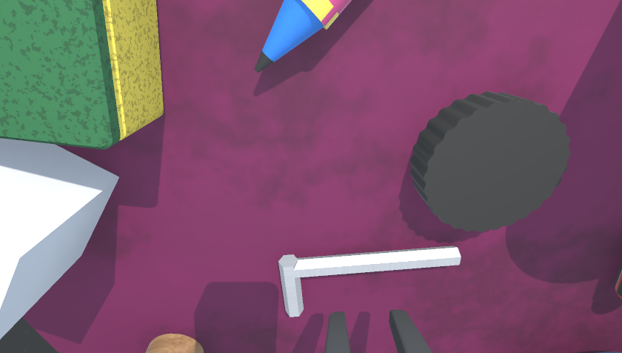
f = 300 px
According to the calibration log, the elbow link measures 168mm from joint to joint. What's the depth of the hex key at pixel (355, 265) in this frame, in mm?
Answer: 137 mm
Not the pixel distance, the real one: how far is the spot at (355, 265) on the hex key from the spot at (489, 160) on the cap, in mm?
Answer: 70 mm
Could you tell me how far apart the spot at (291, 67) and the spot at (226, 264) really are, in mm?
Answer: 96 mm
